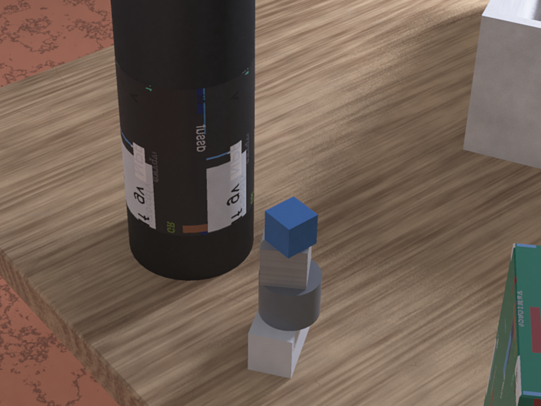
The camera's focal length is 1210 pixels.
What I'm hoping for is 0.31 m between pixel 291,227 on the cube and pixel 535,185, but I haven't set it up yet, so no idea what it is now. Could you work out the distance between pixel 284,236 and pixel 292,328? In the real scene, pixel 284,236 and pixel 292,328 are separated by 0.071 m, point to point.
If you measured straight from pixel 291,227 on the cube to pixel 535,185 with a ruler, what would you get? The distance from pixel 291,227 on the cube to pixel 535,185 is 0.289 m.
